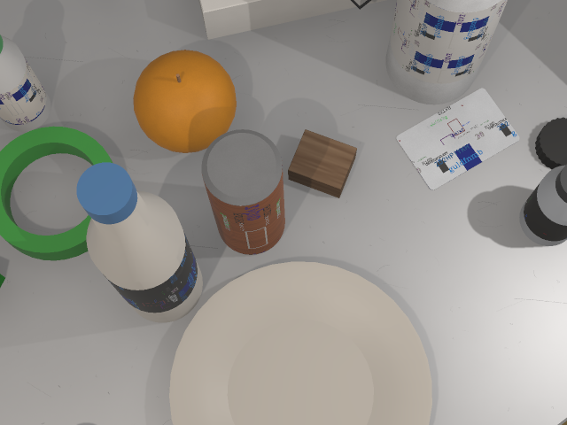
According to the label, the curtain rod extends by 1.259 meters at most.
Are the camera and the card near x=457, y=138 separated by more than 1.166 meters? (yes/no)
no
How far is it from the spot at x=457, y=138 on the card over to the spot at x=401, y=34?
around 0.109 meters
